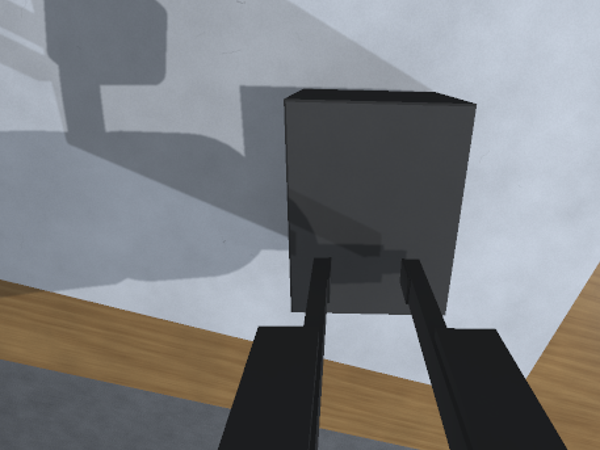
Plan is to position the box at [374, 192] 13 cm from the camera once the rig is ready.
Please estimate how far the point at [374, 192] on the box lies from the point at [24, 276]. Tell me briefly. Around 22.5 cm.
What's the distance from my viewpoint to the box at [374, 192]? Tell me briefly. Estimated at 14.2 cm.
